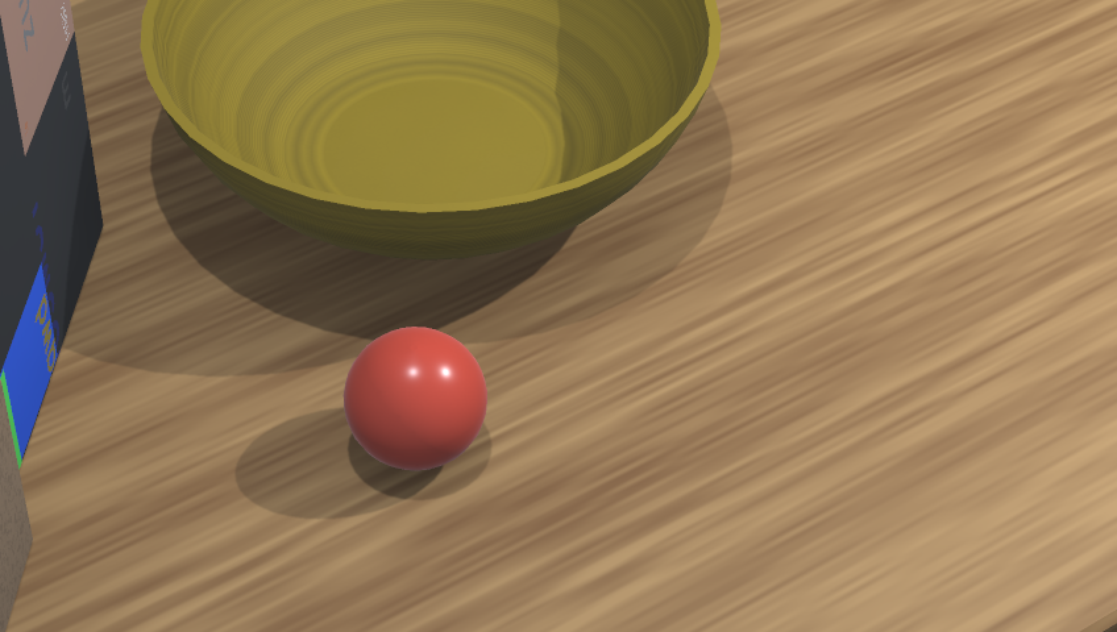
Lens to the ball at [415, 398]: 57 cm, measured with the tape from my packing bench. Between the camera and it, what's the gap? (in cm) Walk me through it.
Distance ≈ 57.0 cm (your figure)
Answer: 57.0 cm
